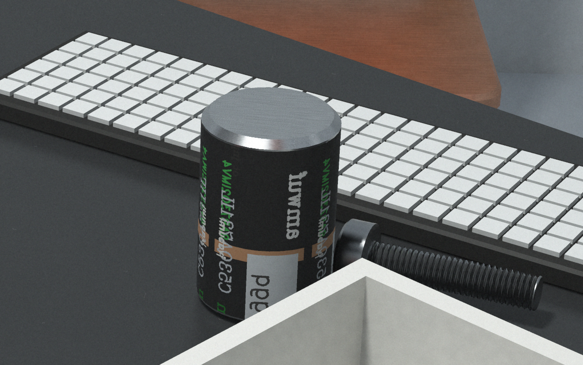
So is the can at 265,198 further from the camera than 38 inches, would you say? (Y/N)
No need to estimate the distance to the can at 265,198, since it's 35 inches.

N.

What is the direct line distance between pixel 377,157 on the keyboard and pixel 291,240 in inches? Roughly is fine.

It comes to 6 inches.

